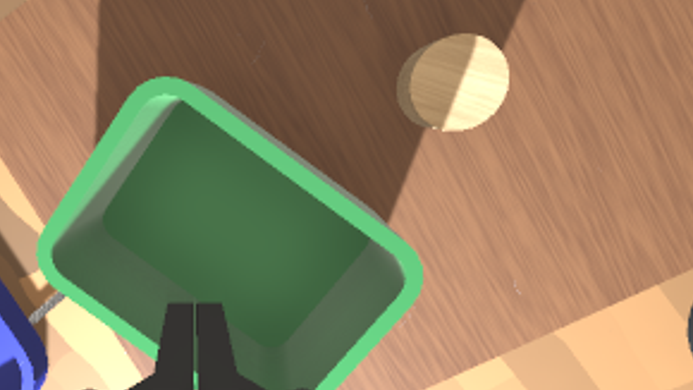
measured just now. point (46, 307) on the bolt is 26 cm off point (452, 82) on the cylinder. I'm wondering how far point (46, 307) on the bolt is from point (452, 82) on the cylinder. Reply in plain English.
The vector from point (452, 82) on the cylinder to point (46, 307) on the bolt has a length of 26 cm.
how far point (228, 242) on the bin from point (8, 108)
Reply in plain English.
Point (228, 242) on the bin and point (8, 108) are 15 cm apart.
